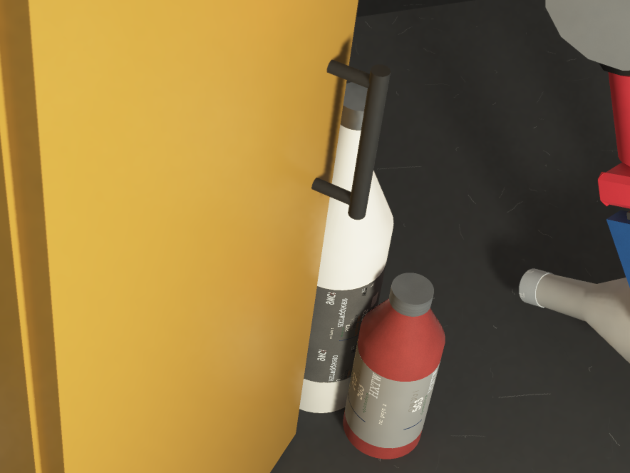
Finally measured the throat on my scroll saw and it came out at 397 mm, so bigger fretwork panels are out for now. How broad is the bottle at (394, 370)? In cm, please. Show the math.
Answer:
Distance from the camera ≈ 93.9 cm
Edge pixels: (355, 357), (436, 373)
Span in pixels = sqrt((436 - 355)^2 + (373 - 357)^2) = 83 px
Focal length ≈ 1270 px
True span = distance from the camera * span in pixels / focal length = 93.9 * 83 / 1270 = 6.1 cm
